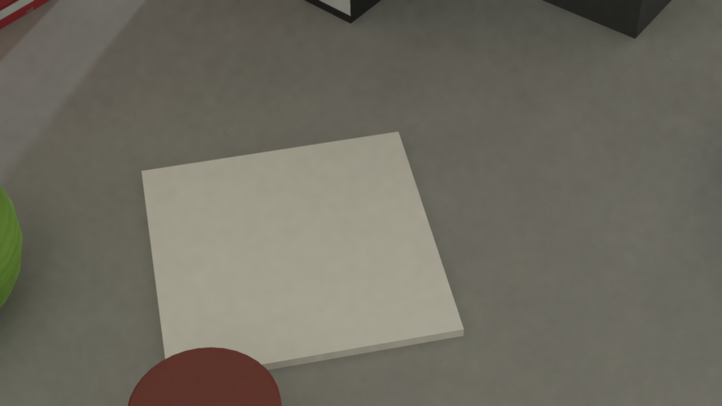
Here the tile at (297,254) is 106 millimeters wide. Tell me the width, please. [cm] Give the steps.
Actual span ≈ 10.6 cm (from the question)
Answer: 10.6 cm
